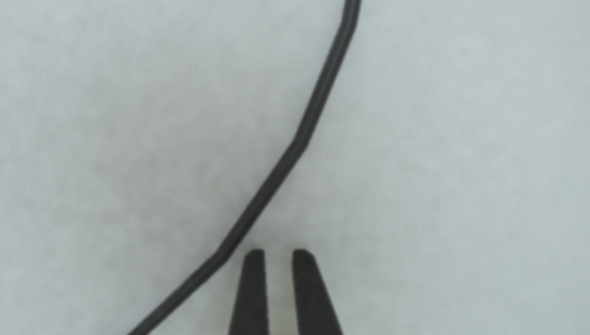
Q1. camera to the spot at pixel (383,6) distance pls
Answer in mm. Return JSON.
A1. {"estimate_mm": 100}

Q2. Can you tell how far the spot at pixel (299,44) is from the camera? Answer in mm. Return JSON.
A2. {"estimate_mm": 99}

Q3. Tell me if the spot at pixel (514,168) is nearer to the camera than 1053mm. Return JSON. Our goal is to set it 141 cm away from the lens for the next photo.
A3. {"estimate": true}

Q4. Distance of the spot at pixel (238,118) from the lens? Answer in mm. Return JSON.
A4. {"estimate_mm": 100}

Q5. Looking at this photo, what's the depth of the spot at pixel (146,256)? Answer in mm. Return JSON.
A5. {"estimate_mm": 104}

